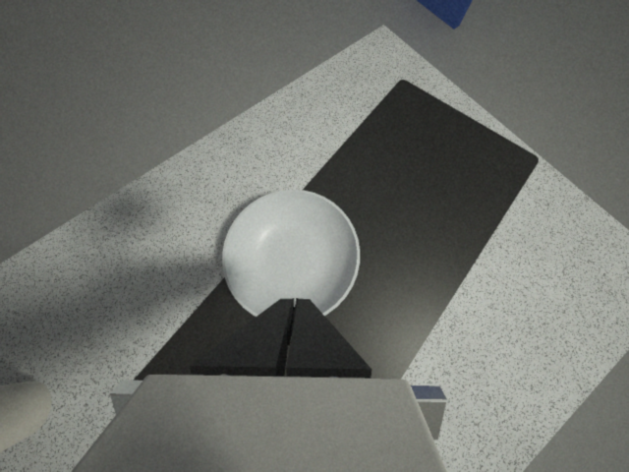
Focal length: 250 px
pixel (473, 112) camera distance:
0.386 meters.
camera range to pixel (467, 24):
1.641 meters.
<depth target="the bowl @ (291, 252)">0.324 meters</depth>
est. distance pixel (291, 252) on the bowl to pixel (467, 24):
2.209 meters.
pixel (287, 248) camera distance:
0.325 meters.
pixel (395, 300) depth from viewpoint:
0.31 meters.
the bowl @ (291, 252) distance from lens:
0.324 meters.
